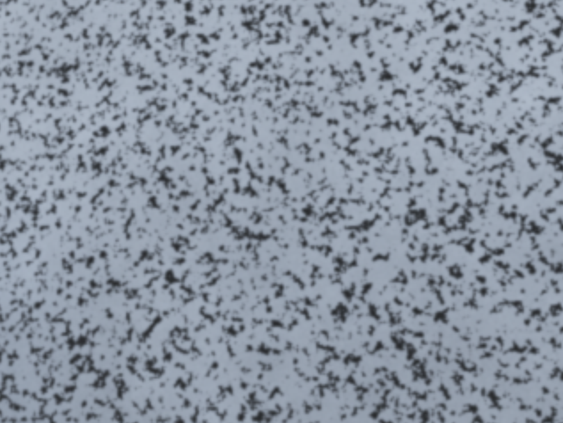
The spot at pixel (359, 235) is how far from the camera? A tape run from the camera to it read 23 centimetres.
23 centimetres
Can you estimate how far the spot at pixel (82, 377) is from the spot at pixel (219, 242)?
5.6 centimetres
